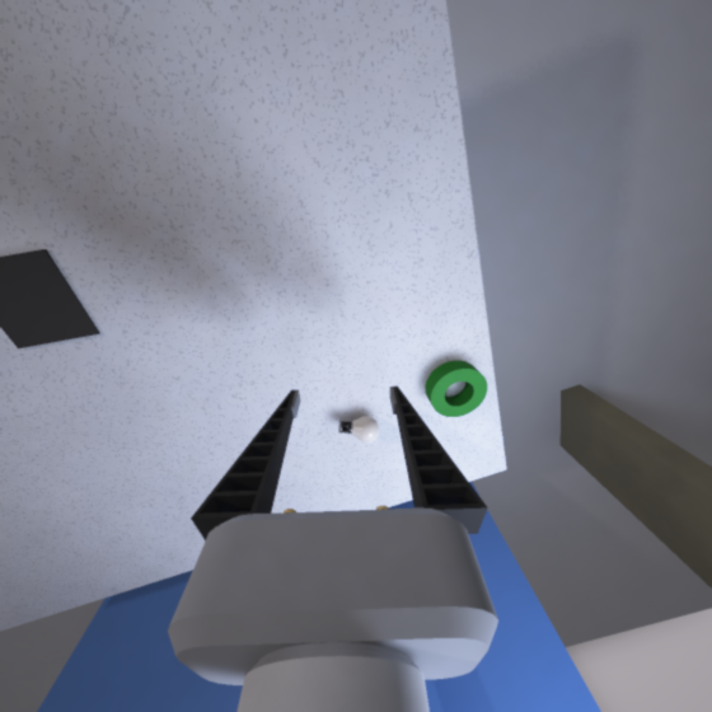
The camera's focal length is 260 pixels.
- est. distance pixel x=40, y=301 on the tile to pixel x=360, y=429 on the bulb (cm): 30
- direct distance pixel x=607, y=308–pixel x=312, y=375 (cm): 137.7
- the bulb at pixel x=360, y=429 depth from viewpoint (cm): 28.4
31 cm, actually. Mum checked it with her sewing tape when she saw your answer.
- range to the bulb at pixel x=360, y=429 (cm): 31
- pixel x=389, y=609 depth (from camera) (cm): 7.5
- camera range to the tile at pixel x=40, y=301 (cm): 23.8
